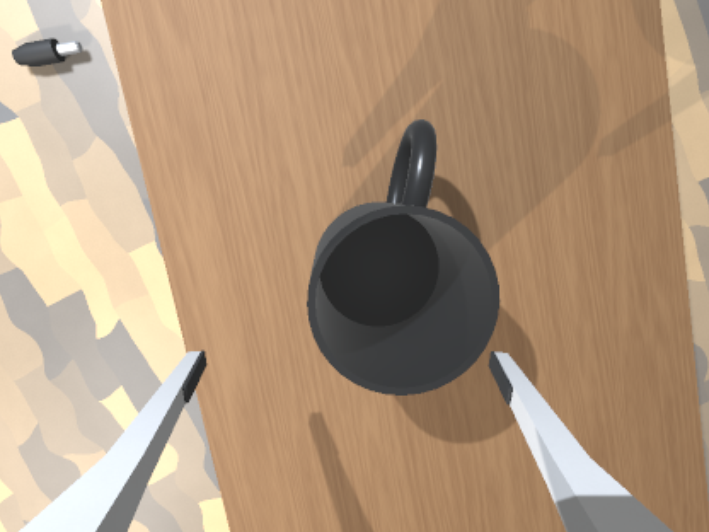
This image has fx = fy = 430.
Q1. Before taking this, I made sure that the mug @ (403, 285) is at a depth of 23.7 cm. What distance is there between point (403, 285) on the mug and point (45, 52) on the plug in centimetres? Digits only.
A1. 21.3

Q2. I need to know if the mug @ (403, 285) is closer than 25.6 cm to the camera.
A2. yes

